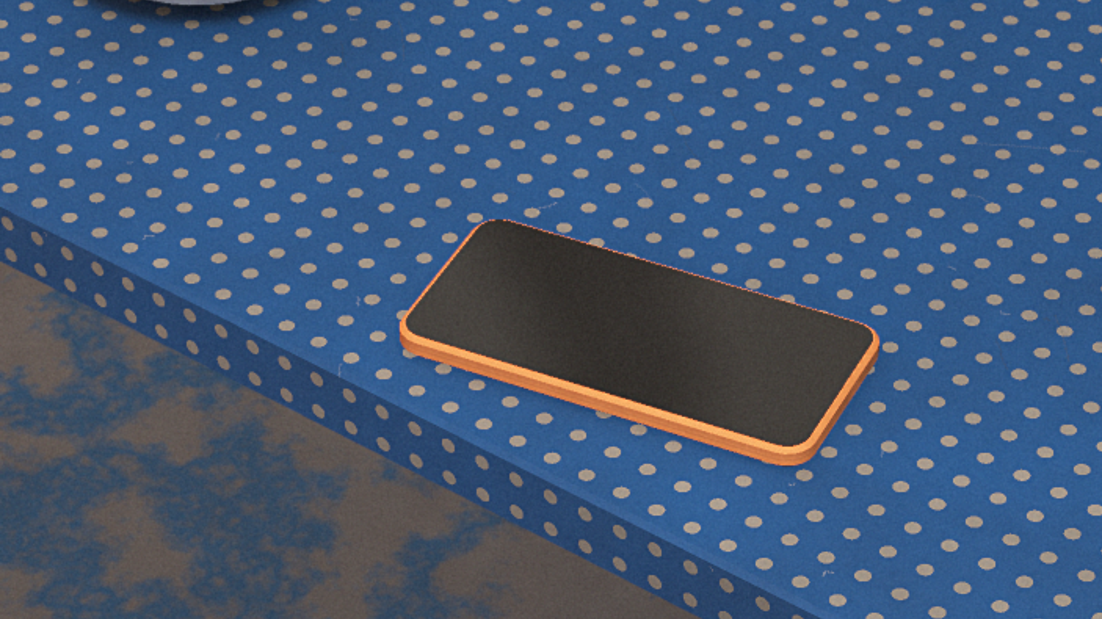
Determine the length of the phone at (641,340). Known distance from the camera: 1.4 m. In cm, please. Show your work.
Depth: about 140.0 cm (from the question)
Endpoints: (432, 281), (848, 402)
Span in pixels = sqrt((848 - 432)^2 + (402 - 281)^2) = 433 px
Focal length: about 4370 px
True span = depth * span in pixels / focal length = 140.0 * 433 / 4370 = 13.9 cm
